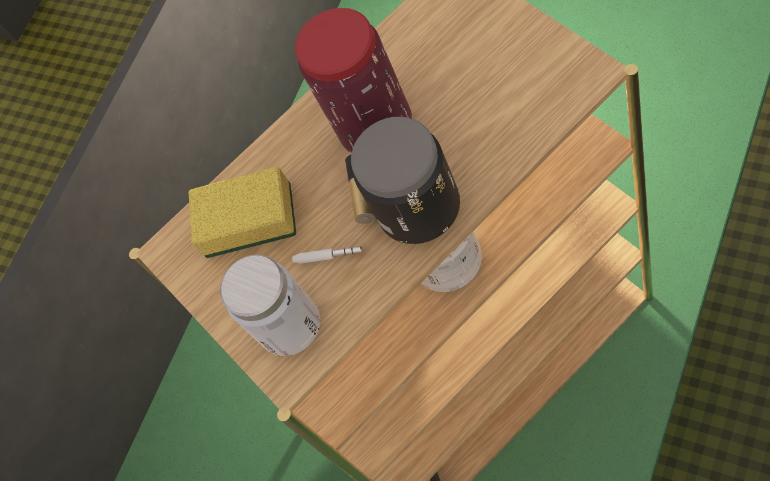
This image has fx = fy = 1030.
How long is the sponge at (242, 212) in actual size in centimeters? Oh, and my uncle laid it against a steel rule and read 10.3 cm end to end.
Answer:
10.3
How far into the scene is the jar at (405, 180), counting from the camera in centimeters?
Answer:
89.9
